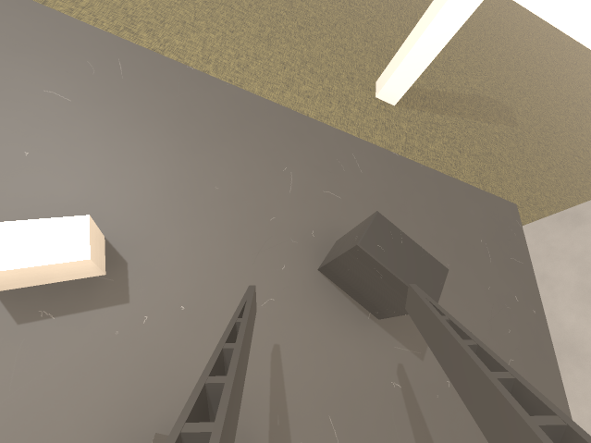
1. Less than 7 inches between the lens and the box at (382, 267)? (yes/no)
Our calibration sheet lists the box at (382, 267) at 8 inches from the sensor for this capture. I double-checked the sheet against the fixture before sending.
No
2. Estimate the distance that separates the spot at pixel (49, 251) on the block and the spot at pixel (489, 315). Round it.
It comes to 16 inches.
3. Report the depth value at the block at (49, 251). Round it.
6 inches.
